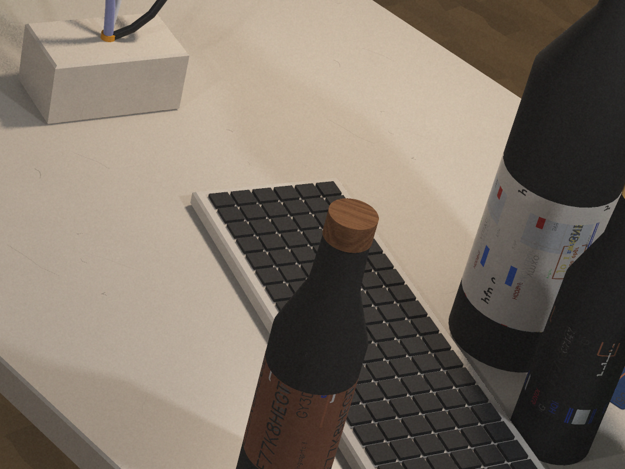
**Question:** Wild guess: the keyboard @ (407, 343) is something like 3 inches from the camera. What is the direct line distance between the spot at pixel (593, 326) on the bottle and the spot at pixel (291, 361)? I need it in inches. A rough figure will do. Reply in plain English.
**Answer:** Close to 9 inches.

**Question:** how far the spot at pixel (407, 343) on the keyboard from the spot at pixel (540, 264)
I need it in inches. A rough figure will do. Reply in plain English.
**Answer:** 5 inches

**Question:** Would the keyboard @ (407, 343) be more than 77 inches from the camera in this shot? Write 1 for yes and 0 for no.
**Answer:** 0

